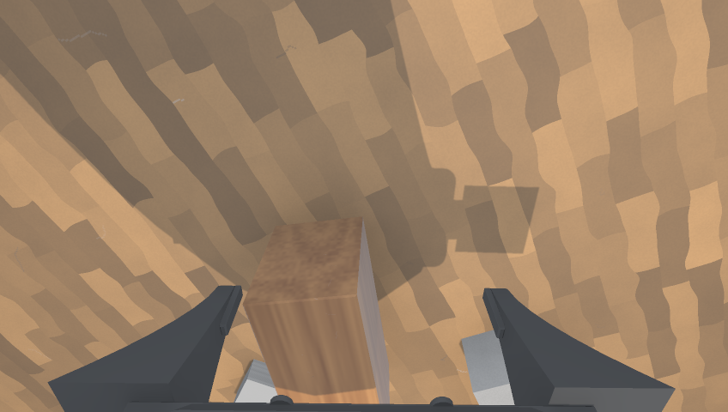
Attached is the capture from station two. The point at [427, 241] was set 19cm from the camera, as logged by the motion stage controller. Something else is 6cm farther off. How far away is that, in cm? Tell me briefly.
That comes to 25cm.

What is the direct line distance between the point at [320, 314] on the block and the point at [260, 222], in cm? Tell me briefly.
I get 6.3cm.

